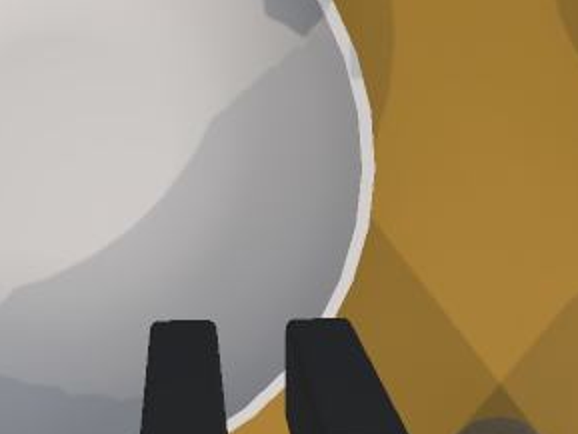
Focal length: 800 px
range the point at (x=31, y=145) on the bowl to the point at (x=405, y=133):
10.6 centimetres
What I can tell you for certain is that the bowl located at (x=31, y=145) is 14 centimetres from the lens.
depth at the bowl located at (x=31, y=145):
14 centimetres
